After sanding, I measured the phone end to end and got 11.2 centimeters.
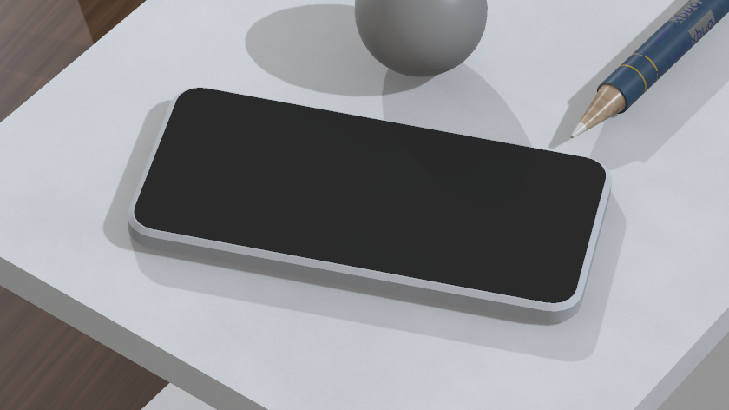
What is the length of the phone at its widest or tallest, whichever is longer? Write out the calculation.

Physical size = 11.2 cm (your figure)
No estimate is needed, so the answer is 11.2 cm.
